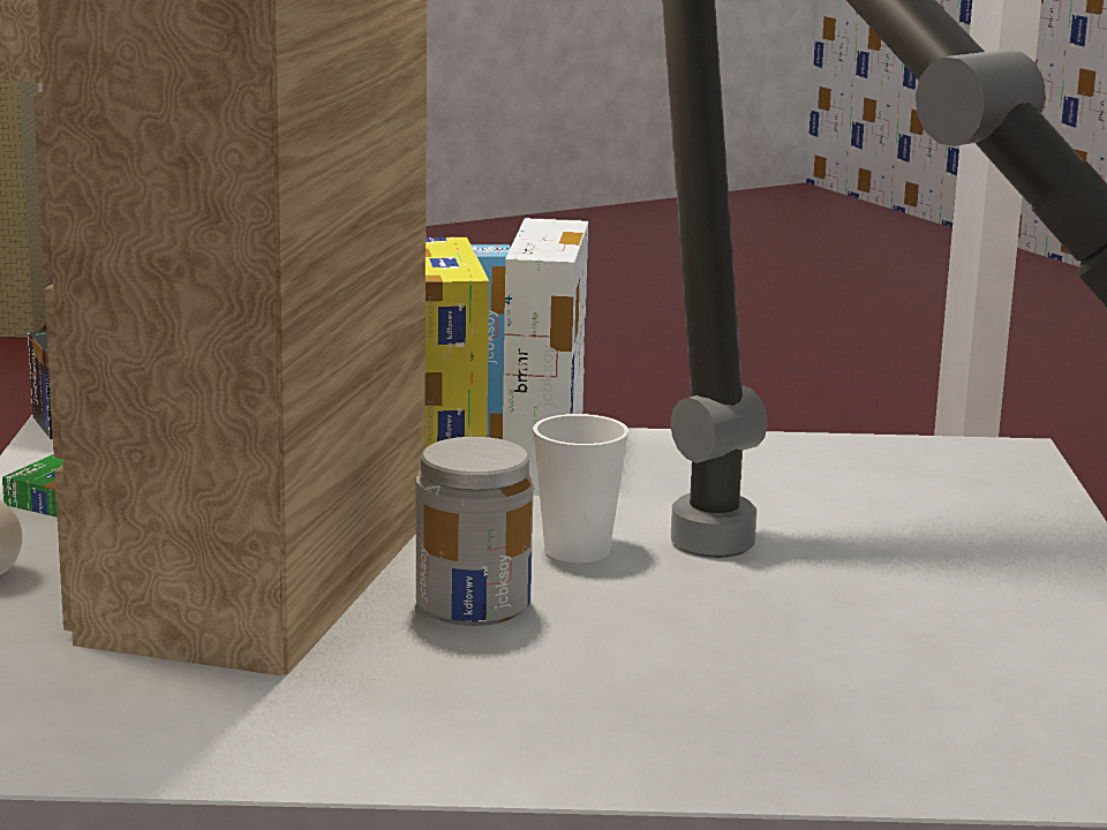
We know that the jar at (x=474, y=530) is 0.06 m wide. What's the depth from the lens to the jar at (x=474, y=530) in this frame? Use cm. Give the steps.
Physical size = 6.0 cm, as given
Edges: (417, 530), (532, 532)
Size in pixels = √((532 − 417)² + (532 − 530)²) = 115 px
Focal length ≈ 2060 px
Depth = focal length × physical size ÷ size in pixels = 2060 × 6.0 ÷ 115 = 107.5 cm
